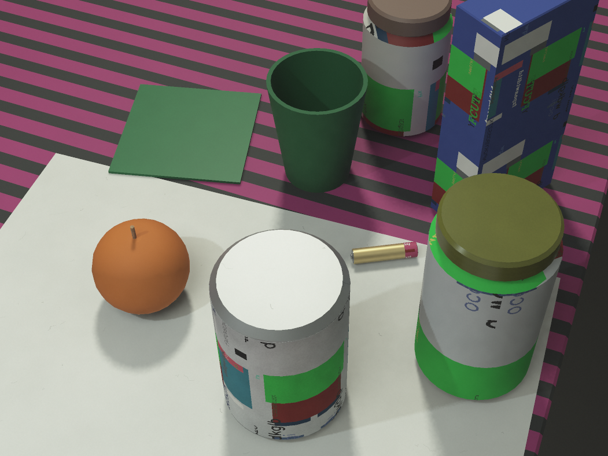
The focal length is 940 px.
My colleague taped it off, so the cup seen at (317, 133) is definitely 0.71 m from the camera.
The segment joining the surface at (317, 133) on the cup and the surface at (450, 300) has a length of 0.2 m.
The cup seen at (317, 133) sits 0.71 m from the camera.
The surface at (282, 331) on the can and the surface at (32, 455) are 0.21 m apart.
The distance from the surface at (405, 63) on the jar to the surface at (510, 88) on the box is 0.13 m.
